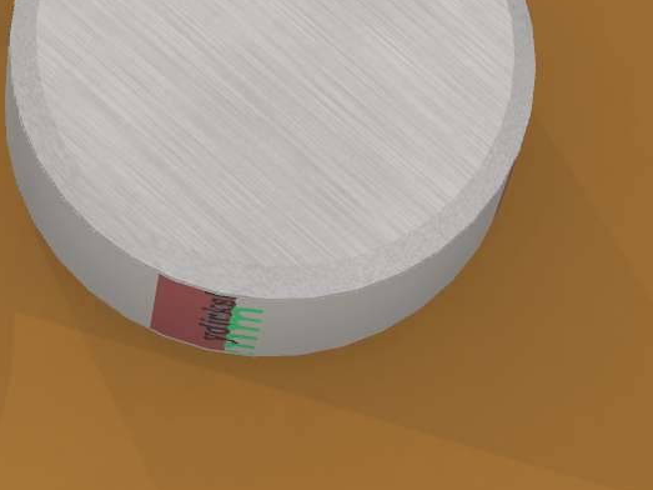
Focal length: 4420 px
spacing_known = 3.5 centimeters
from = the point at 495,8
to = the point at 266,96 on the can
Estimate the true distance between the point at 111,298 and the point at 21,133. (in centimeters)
2.8
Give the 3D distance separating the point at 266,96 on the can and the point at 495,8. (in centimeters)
3.5
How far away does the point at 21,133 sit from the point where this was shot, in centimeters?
60.9
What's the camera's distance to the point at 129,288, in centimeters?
61.1
